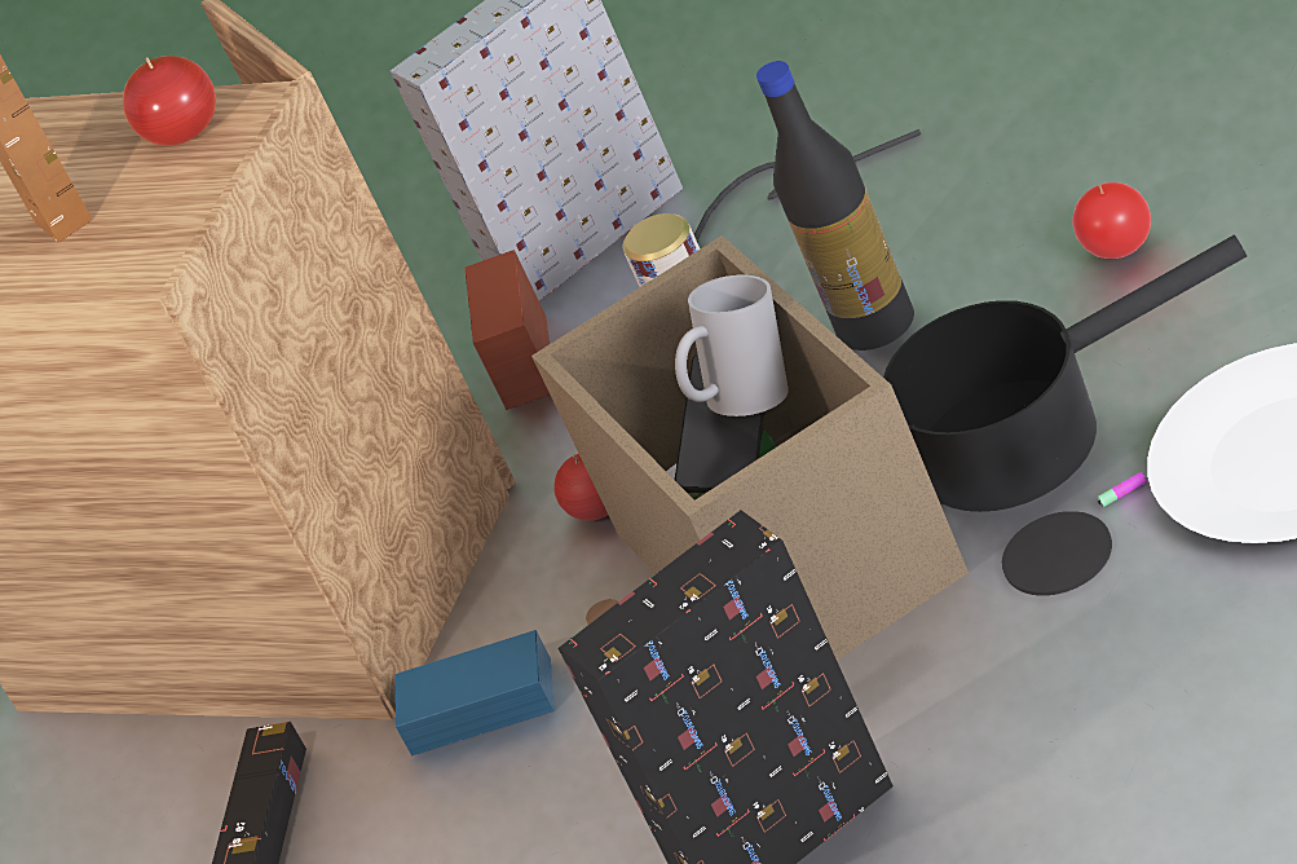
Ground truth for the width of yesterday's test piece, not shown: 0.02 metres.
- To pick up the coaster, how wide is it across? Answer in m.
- 0.09 metres
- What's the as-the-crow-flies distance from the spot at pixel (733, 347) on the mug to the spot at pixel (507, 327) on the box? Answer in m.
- 0.42 metres
